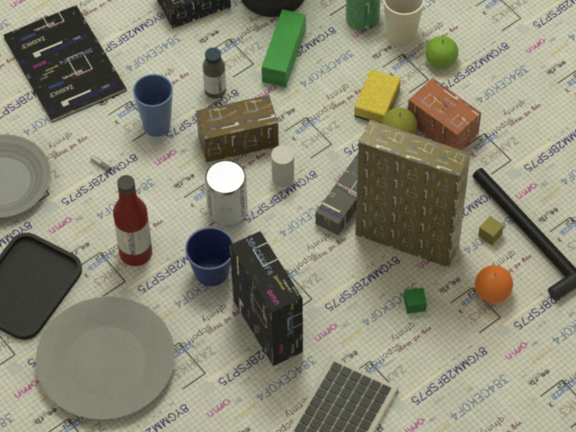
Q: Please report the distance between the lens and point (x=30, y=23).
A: I'd estimate 3.9 m.
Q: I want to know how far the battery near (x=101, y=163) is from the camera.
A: 3.71 m.
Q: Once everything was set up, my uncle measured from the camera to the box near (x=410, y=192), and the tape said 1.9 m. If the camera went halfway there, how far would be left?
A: That would be 0.95 m.
